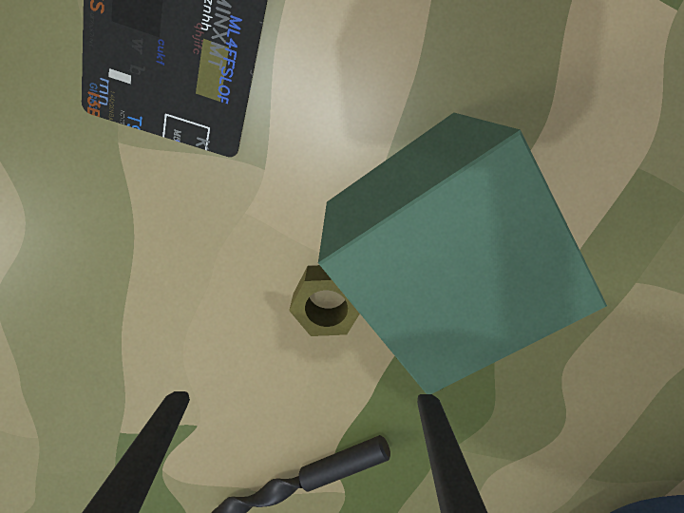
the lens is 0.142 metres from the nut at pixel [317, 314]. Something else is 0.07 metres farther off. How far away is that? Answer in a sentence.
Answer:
It works out to 0.212 metres.
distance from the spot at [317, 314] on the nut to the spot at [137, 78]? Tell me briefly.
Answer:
0.097 metres
